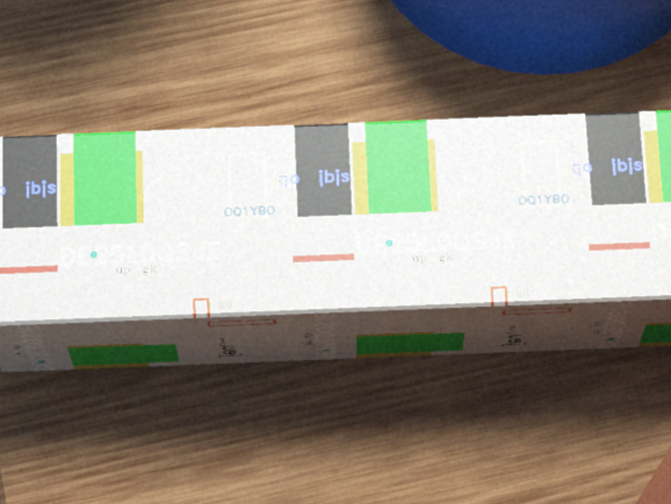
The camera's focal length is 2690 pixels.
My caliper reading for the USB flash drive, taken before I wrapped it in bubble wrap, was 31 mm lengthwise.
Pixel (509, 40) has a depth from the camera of 670 mm.
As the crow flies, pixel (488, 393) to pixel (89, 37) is 138 mm.
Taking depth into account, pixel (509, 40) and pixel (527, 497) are 114 mm apart.
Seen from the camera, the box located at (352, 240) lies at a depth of 632 mm.
